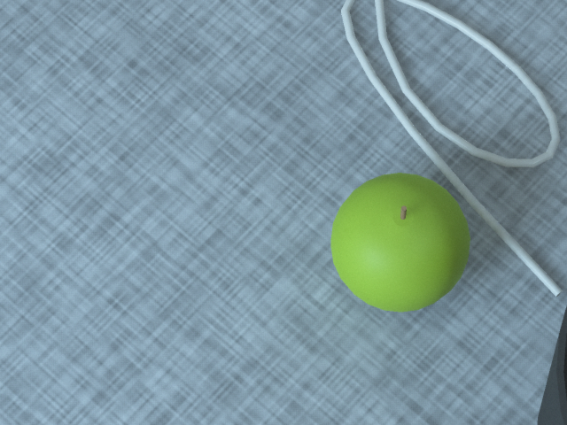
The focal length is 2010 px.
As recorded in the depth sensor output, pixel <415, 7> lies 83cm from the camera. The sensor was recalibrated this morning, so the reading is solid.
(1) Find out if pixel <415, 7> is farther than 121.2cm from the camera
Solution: No.
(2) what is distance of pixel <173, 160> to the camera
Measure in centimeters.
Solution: 80.5
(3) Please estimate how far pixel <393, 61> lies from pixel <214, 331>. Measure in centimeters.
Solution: 13.6
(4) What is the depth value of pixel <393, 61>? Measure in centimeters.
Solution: 81.7
